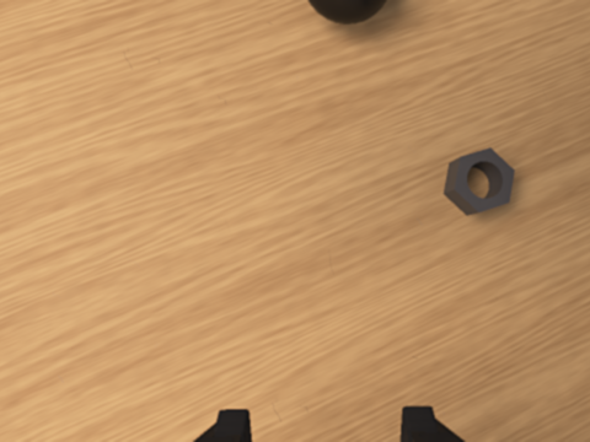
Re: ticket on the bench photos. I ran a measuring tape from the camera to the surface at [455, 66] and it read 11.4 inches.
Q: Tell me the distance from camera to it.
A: 11.4 inches
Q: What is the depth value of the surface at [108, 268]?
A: 10.4 inches
